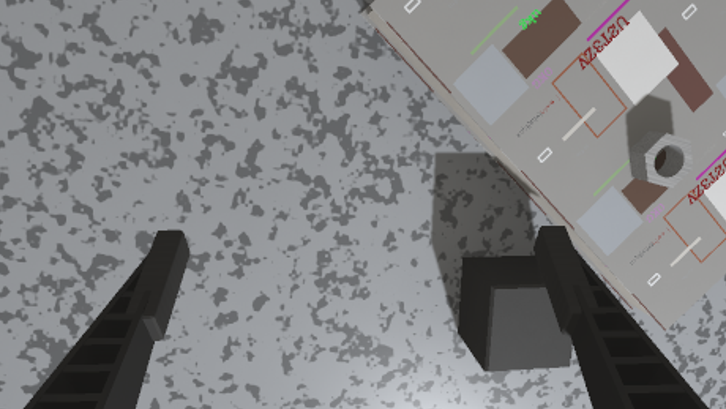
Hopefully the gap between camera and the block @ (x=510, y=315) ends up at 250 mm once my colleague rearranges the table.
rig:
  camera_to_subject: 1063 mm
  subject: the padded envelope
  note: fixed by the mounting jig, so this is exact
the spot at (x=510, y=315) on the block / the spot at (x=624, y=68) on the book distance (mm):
104
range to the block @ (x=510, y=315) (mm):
206
